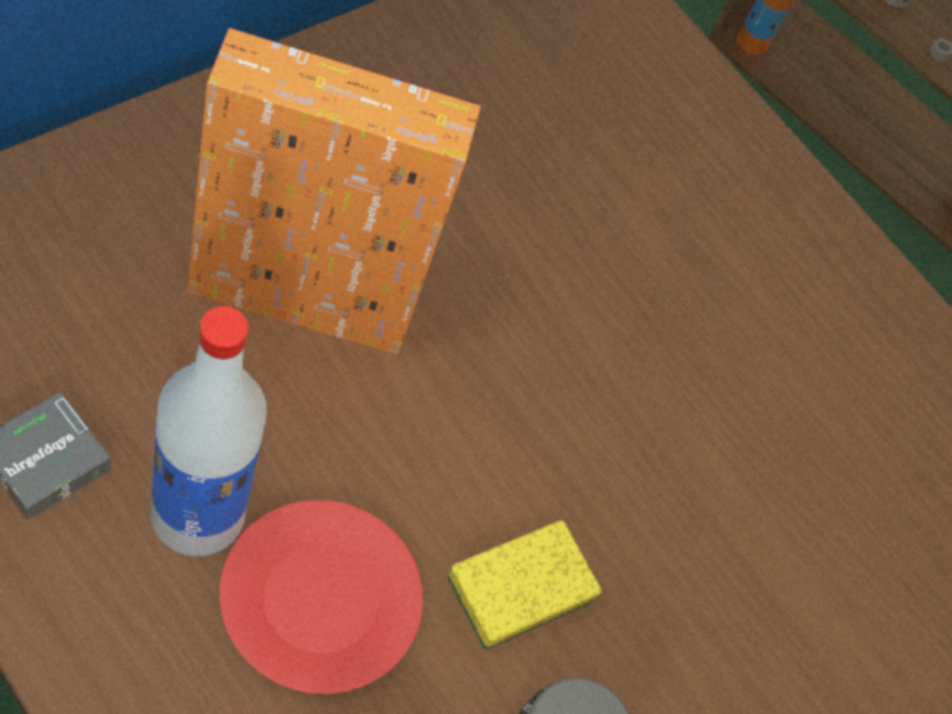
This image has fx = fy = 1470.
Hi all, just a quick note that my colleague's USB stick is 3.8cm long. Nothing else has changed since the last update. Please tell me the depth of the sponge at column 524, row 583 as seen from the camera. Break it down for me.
Real size ~ 11.0 cm
Endpoints: (465, 609), (582, 557)
Size in pixels = sqrt((582 - 465)**2 + (609 - 557)**2) = 128 px
Depth = focal length * real size / size in pixels = 1470 * 11.0 / 128 = 126.3 cm
